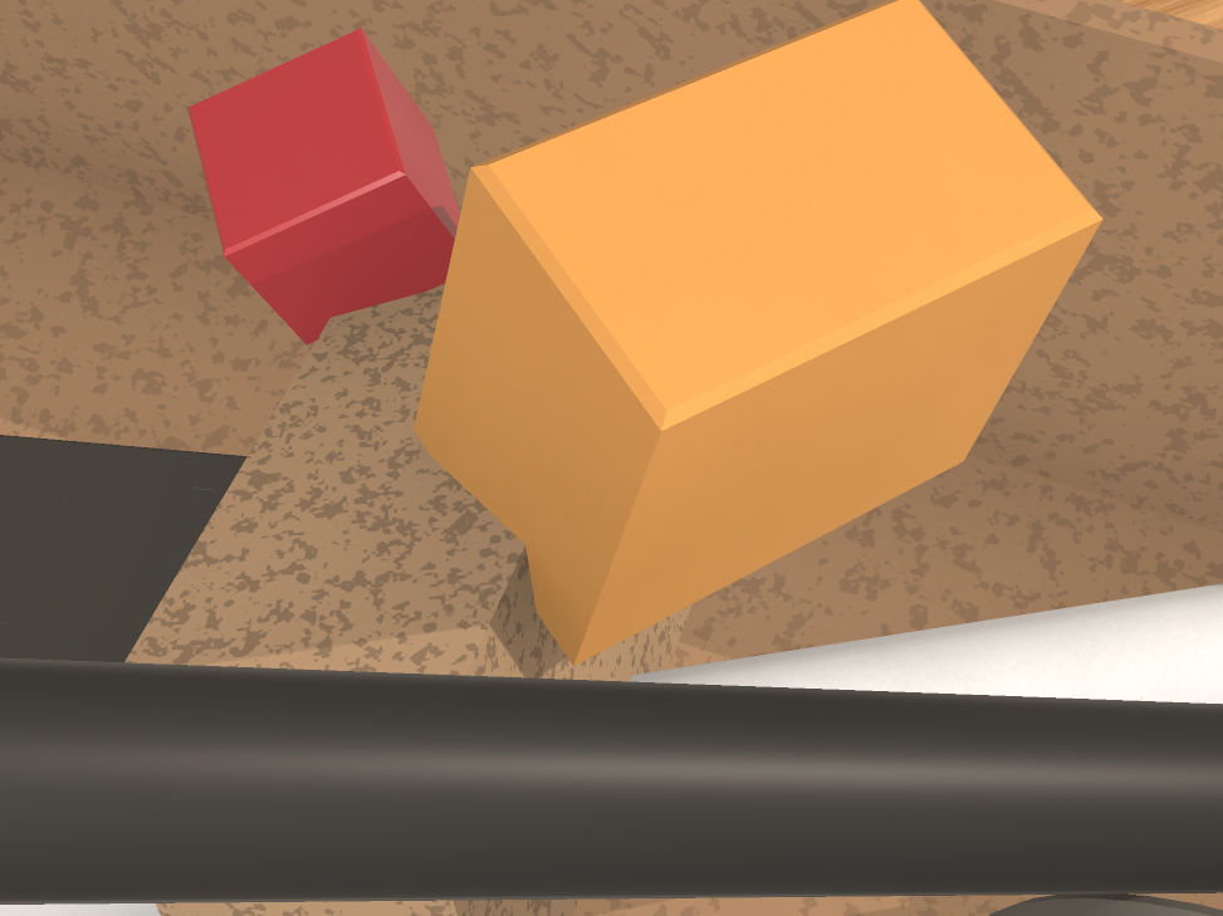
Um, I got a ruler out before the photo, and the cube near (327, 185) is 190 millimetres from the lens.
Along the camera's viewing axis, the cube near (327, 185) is 190 millimetres out.
